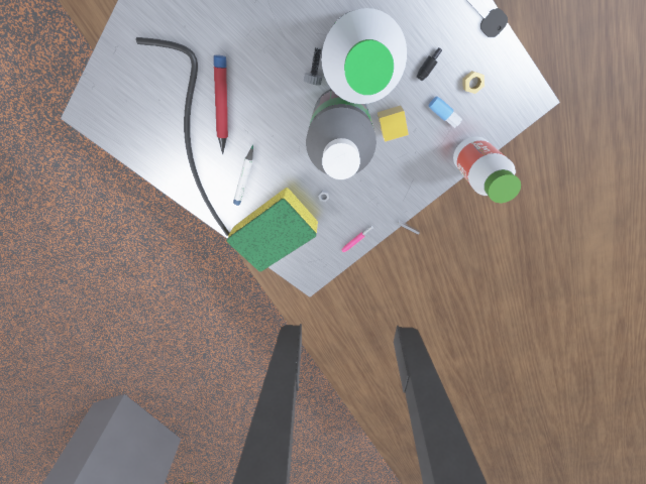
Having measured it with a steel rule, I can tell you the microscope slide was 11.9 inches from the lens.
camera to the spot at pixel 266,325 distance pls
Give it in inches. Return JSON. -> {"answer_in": 62.1}
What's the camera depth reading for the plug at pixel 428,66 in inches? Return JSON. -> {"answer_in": 14}
